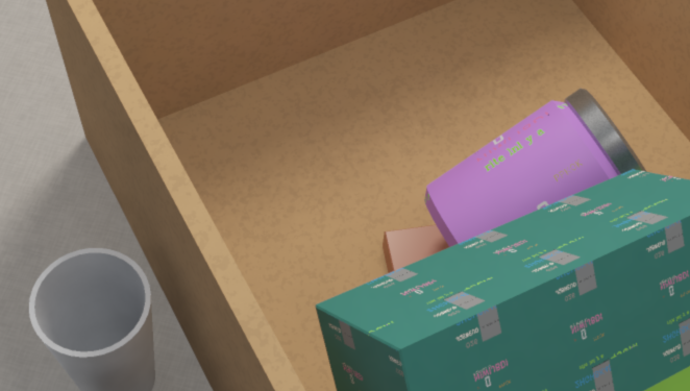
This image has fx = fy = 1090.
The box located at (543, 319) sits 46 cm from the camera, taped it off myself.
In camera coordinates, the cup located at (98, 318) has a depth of 66.6 cm.
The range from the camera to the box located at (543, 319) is 46 cm.
